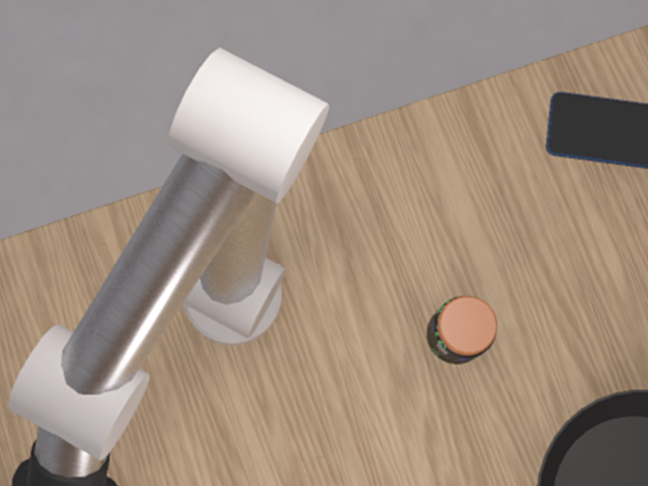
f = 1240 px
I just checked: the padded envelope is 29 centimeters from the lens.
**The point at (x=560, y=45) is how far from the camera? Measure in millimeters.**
2306 mm

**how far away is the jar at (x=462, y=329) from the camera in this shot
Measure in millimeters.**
1293 mm

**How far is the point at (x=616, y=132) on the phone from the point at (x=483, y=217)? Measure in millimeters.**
185 mm

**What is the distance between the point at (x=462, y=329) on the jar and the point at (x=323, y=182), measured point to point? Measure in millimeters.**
248 mm

